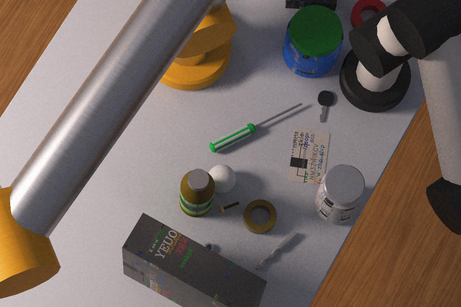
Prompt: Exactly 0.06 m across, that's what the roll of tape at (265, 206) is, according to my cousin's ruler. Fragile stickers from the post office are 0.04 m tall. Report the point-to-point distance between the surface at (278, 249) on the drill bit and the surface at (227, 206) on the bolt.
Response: About 0.12 m.

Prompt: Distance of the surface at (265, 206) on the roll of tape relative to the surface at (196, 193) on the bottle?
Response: About 0.16 m.

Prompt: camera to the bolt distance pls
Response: About 2.78 m.

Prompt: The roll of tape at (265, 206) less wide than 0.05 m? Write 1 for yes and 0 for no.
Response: 0

